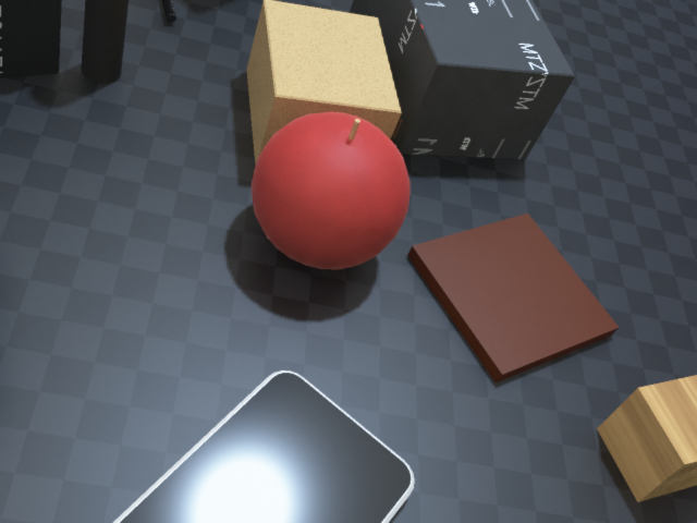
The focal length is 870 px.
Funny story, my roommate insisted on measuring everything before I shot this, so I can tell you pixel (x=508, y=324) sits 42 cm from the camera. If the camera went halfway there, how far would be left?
21 cm.
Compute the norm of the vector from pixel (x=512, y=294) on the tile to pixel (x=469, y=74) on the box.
11.6 cm.
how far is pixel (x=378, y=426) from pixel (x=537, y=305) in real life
11.3 cm.
